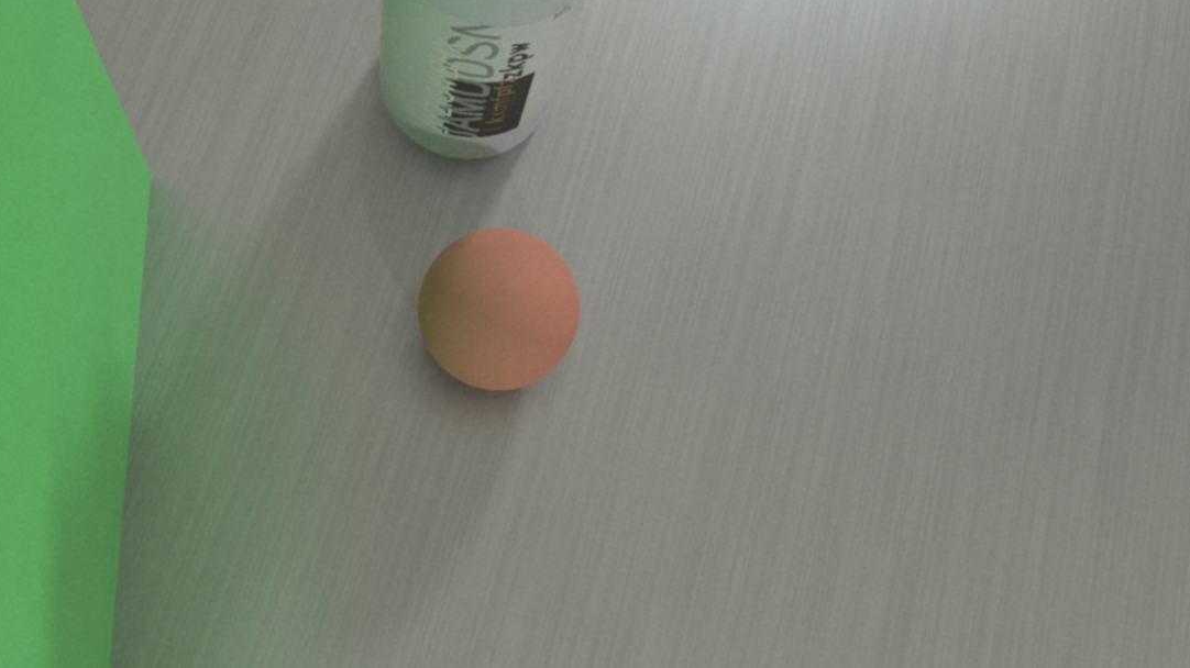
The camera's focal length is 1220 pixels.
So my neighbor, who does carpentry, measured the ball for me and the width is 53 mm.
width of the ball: 53 mm.
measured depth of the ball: 391 mm.
